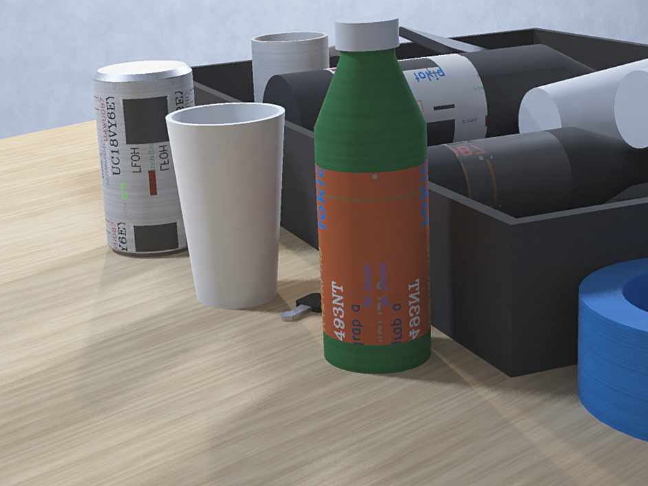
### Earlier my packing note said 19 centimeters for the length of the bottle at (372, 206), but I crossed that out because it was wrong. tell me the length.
17.1 centimeters

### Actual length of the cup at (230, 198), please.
12.2 centimeters

